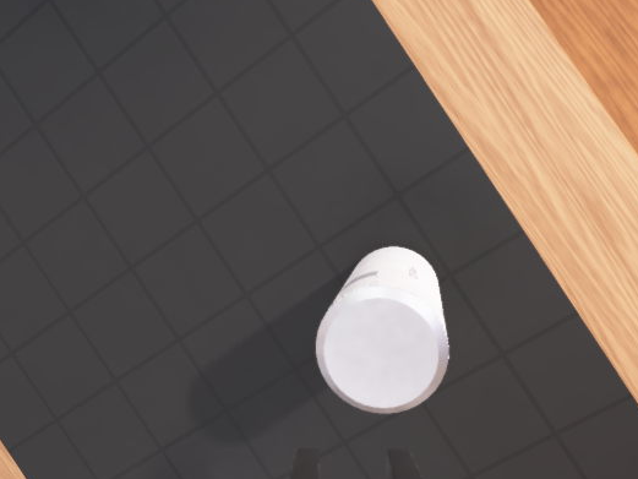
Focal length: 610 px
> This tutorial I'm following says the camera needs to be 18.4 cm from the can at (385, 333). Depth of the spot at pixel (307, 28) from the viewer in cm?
Somewhere near 36.3 cm.
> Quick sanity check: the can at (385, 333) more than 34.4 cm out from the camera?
no
